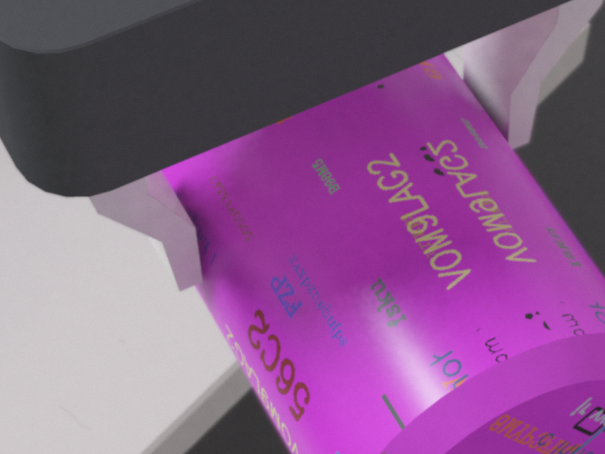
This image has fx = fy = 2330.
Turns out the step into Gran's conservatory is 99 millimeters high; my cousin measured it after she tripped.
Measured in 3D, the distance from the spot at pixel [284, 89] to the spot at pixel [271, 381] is 66 millimeters.
